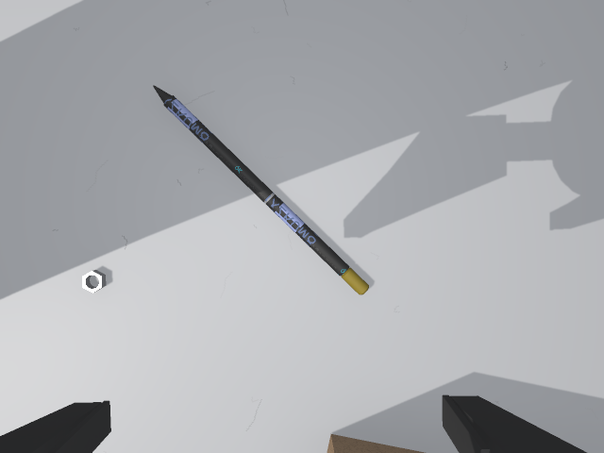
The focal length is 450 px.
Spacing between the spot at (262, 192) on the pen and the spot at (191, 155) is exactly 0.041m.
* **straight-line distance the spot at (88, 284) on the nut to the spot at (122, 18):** 0.132m
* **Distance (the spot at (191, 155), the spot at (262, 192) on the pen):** 0.041m
